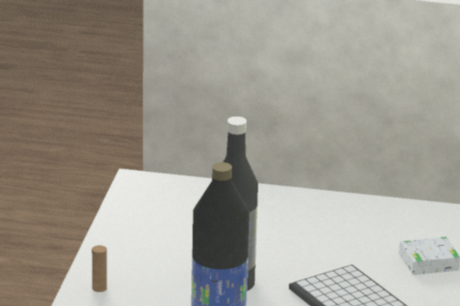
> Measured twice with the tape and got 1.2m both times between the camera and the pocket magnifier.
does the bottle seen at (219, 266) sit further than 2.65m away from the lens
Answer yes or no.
yes
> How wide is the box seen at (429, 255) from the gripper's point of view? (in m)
0.1
